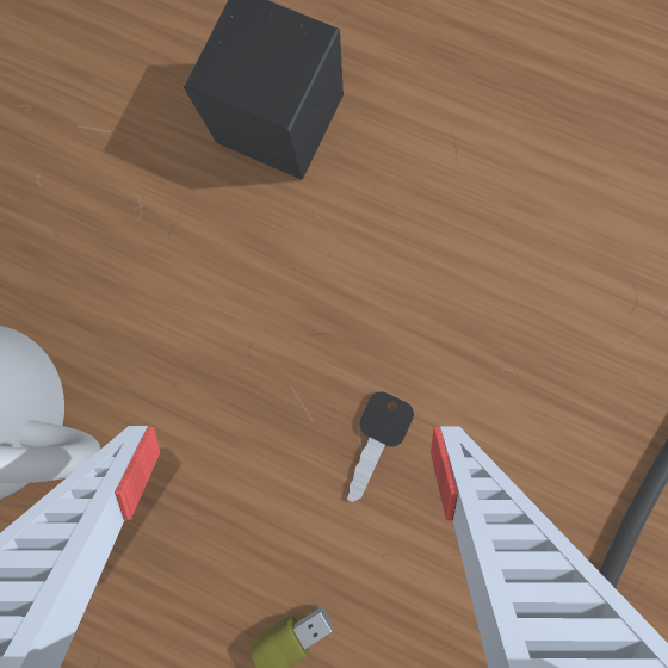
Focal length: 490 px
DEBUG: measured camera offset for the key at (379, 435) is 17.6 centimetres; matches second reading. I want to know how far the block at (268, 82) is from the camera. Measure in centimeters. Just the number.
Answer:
15.4
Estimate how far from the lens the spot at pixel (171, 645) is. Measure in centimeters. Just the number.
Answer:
17.5
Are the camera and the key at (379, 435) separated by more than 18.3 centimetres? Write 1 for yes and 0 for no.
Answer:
0
